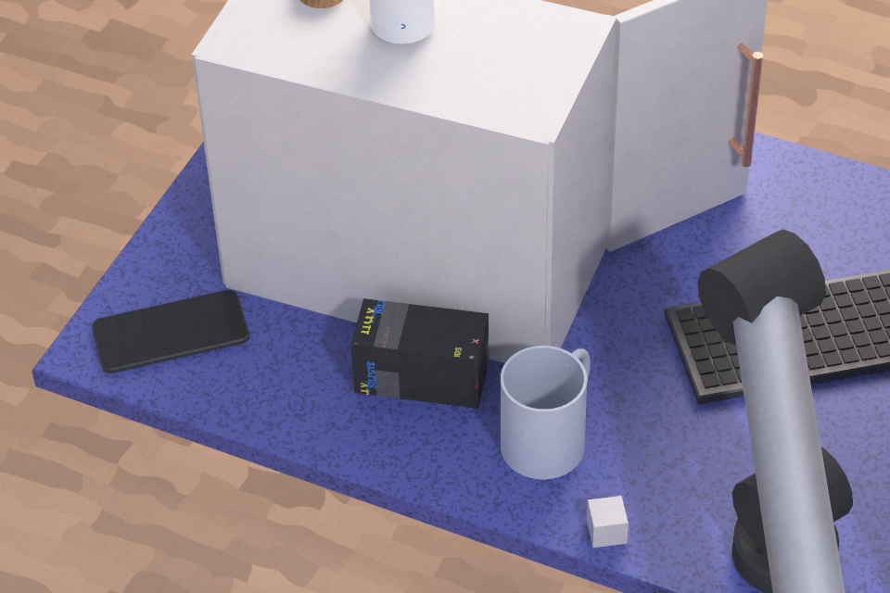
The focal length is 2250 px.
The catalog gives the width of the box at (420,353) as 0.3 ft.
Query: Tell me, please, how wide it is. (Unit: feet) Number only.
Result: 0.3
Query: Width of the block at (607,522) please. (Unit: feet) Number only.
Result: 0.1
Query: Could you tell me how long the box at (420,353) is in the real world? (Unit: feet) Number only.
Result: 0.4
